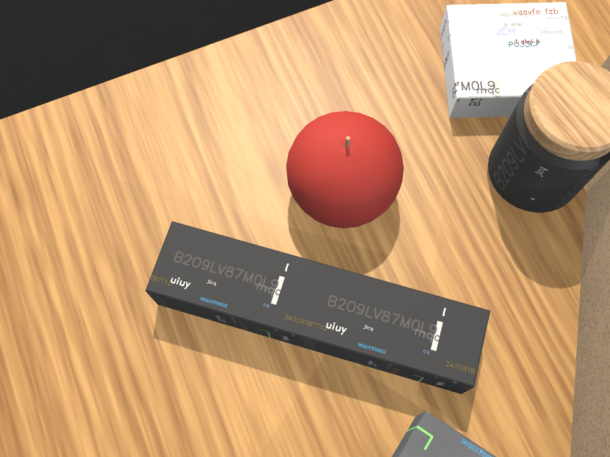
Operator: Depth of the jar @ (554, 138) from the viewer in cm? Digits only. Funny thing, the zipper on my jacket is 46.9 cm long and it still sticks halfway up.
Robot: 38.4
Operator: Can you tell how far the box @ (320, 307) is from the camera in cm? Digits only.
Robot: 41.1
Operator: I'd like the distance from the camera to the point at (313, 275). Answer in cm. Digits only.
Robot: 41.8
